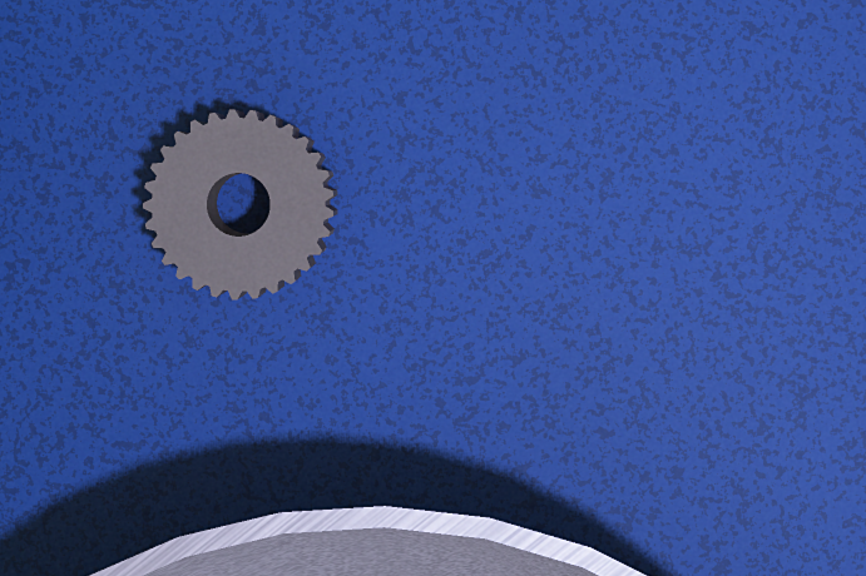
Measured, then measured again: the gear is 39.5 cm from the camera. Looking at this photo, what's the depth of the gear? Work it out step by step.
Depth: about 39.5 cm (your figure)
So the depth is 39.5 cm.
